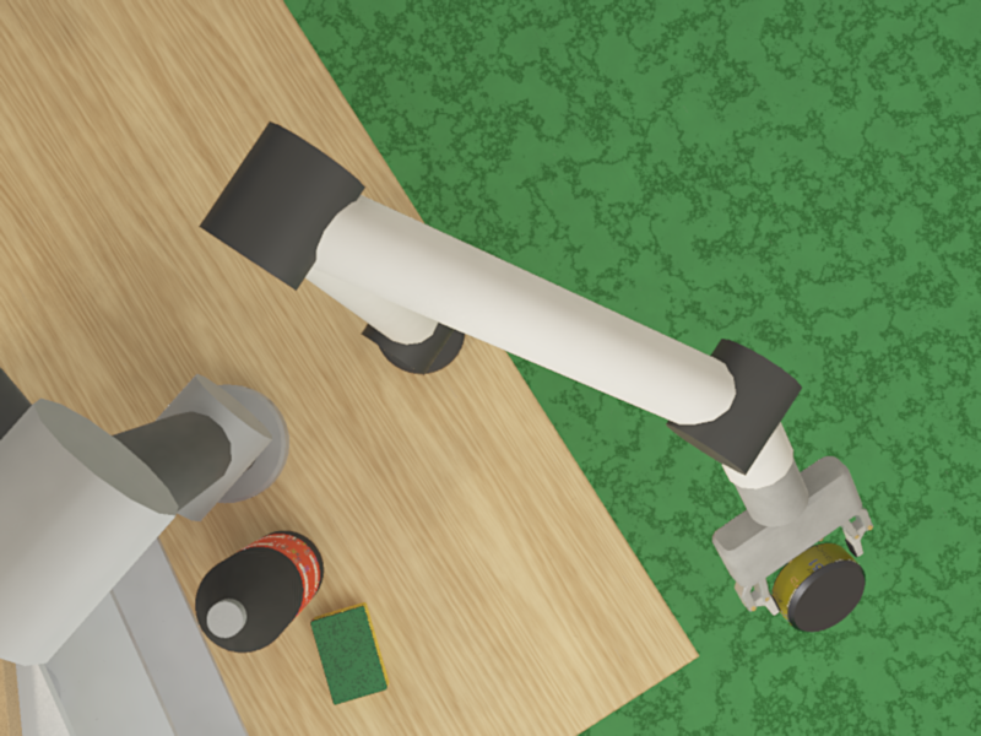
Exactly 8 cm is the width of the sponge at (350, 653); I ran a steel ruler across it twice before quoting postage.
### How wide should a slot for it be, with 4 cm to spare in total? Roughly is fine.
Going by the figure you gave, it's 12 cm.

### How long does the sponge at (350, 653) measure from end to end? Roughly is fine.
12 cm.

